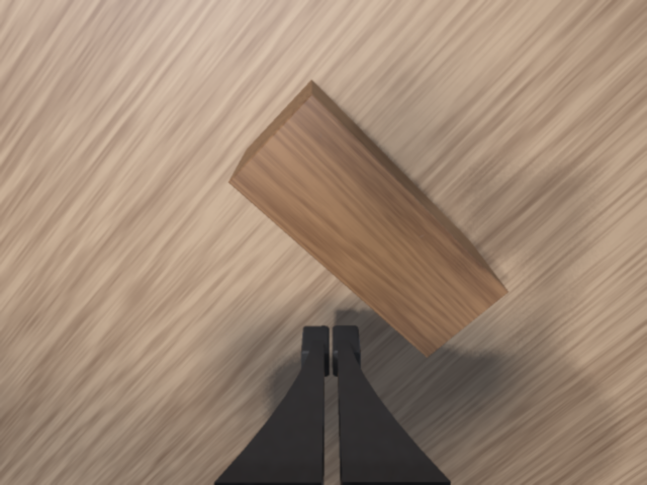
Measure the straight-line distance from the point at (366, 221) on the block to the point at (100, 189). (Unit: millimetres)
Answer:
113mm
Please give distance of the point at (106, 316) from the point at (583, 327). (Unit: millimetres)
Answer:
218mm
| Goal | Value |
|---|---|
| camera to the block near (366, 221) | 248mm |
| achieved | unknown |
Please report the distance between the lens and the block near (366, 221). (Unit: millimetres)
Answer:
162mm
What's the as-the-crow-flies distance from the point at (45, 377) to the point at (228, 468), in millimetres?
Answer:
167mm
